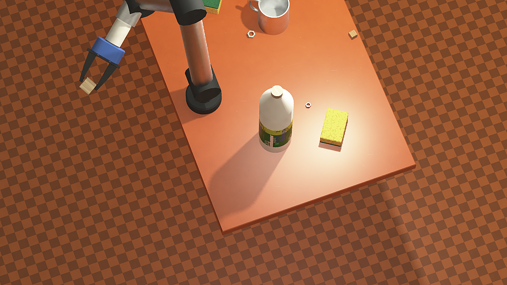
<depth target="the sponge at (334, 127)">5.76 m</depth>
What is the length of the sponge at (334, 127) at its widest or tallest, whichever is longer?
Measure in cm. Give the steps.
Depth: about 576.0 cm (as stated)
Endpoints: (329, 144), (338, 110)
Apparent size = sqrt((338 - 329)^2 + (144 - 110)^2) = 35 px
Focal length: about 1750 px
Actual size = depth * apparent size / focal length = 576.0 * 35 / 1750 = 11.5 cm
